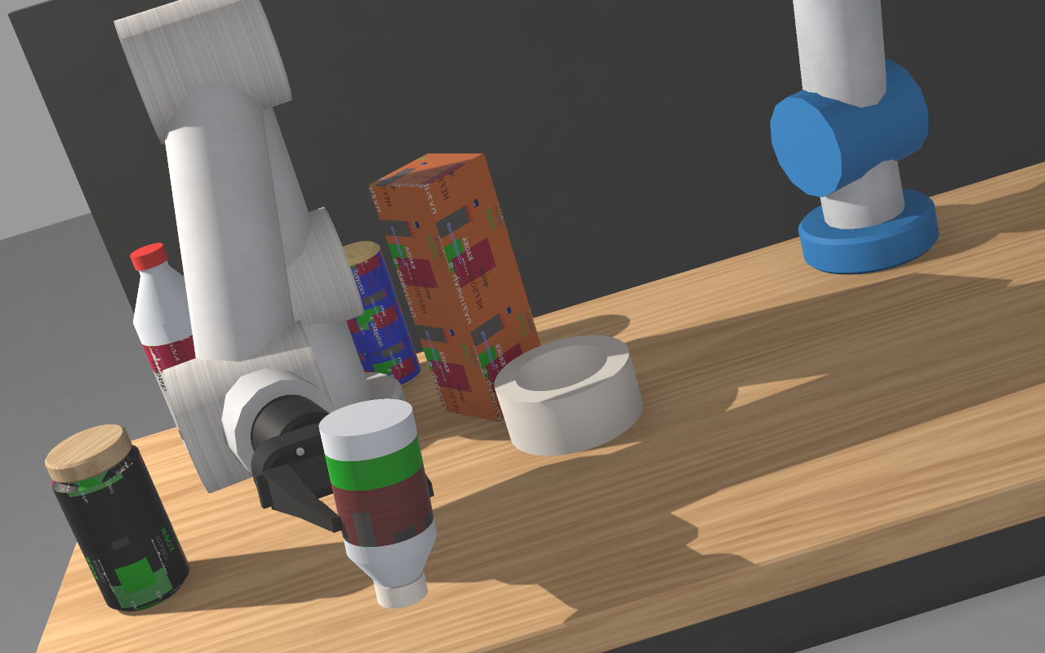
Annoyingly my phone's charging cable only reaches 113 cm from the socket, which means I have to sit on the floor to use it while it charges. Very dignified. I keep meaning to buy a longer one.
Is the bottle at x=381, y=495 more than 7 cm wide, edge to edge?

No

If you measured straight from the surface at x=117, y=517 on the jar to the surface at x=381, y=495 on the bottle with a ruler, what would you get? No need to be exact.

~32 cm

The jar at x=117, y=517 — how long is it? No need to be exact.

~14 cm

